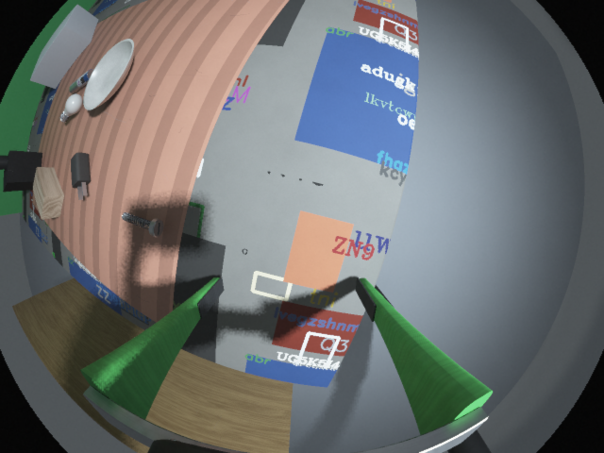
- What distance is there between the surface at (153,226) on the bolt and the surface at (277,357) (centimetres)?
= 15.9
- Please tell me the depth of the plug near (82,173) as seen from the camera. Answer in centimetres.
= 12.5
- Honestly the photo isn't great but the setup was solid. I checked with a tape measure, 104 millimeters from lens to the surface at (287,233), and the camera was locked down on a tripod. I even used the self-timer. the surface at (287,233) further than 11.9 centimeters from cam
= No
